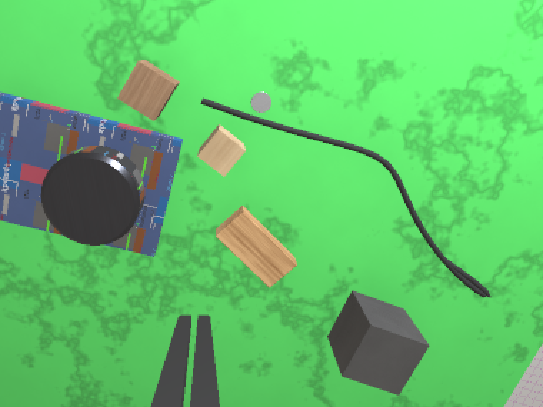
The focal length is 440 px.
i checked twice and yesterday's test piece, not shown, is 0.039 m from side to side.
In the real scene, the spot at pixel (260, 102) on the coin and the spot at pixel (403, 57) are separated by 0.131 m, point to point.
